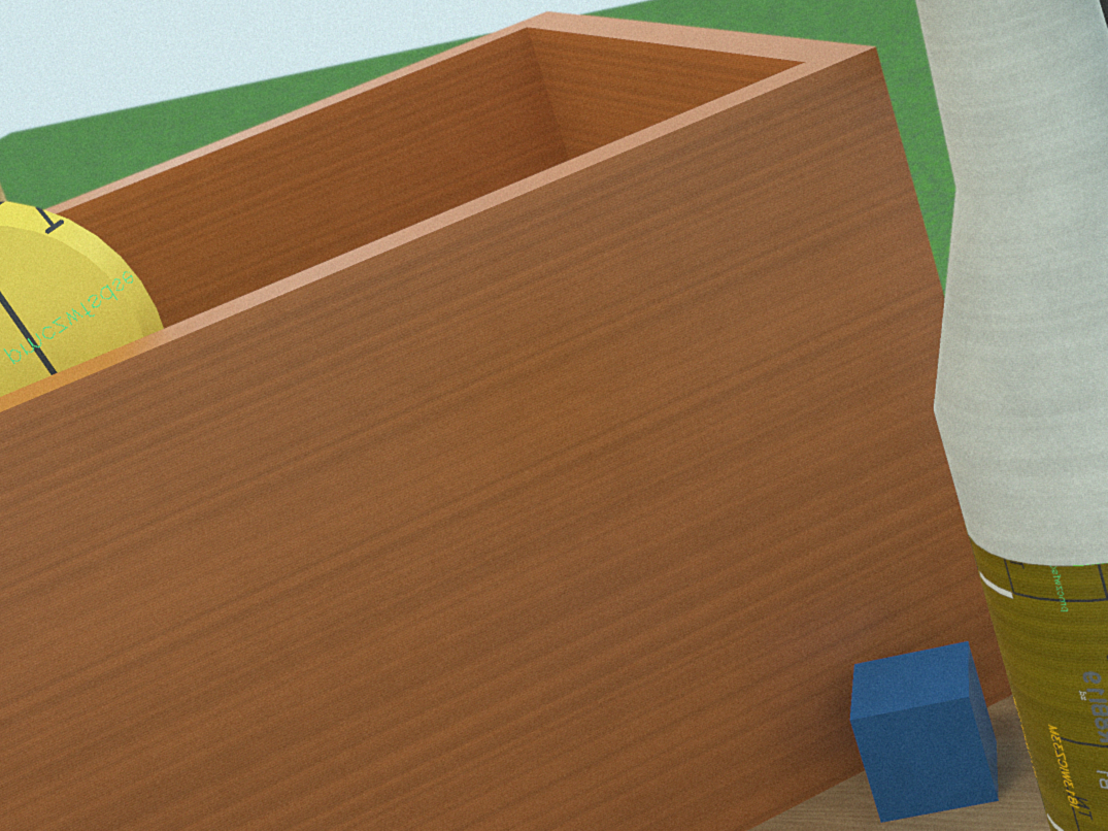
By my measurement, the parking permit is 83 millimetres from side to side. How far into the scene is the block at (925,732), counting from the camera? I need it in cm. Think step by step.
True size ≈ 3.3 cm
Endpoints: (858, 746), (990, 719)
Size in pixels = √((990 - 858)² + (746 - 719)²) = 135 px
Focal length ≈ 2480 px
Depth = focal length × true size / size in pixels = 2480 × 3.3 / 135 = 60.6 cm
